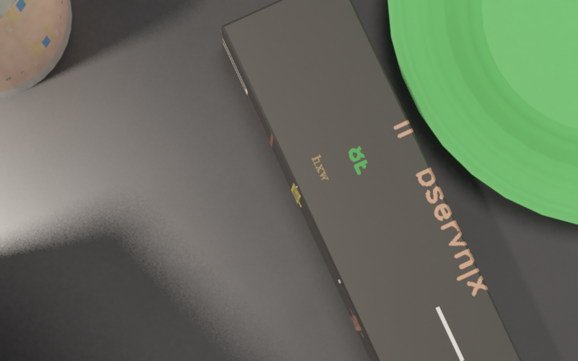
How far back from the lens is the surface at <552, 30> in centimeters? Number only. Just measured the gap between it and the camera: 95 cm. 95
